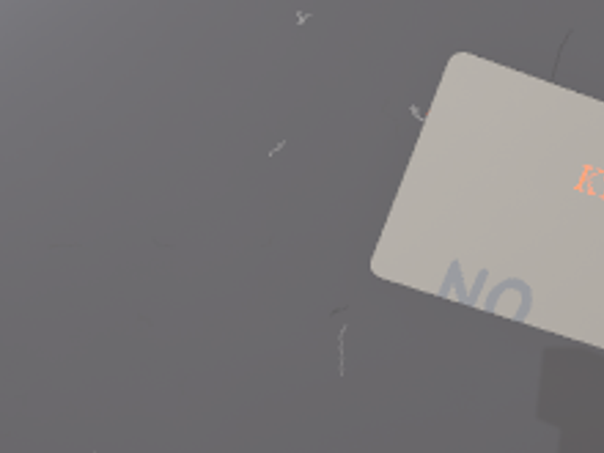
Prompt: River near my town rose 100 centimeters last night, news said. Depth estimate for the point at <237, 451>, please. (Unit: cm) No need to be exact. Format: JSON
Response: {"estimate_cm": 26}

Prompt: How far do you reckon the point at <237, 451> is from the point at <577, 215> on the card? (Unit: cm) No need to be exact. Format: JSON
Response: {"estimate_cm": 10}

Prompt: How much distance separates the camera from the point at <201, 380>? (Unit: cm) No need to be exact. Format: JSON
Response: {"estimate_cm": 26}

